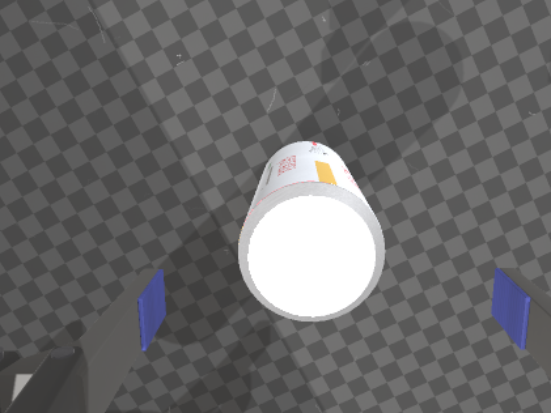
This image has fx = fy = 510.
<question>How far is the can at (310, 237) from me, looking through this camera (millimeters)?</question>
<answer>176</answer>
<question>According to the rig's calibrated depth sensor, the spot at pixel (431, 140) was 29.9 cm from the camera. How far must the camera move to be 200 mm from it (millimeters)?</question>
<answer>99</answer>
